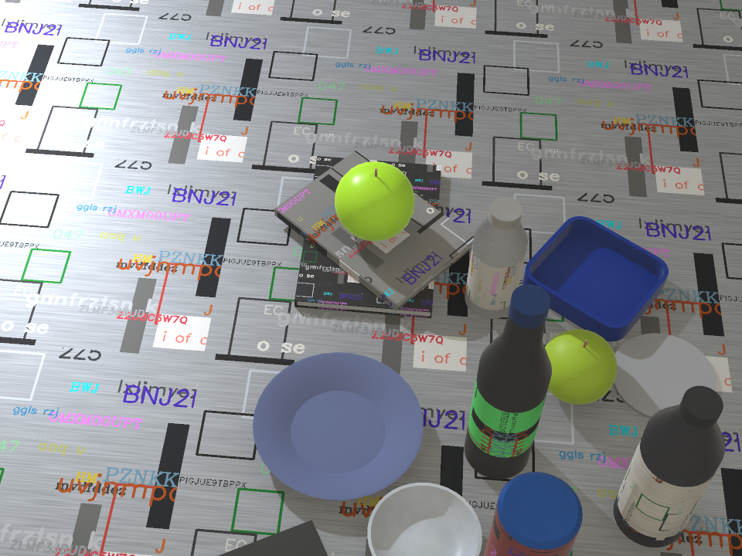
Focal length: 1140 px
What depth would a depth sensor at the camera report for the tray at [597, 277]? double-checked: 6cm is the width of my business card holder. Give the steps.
Real size: about 12.4 cm
Endpoints: (543, 246), (647, 308)
Apparent size = sqrt((647 - 543)^2 + (308 - 246)^2) = 121 px
Distance = focal length * real size / apparent size = 1140 * 12.4 / 121 = 116.8 cm
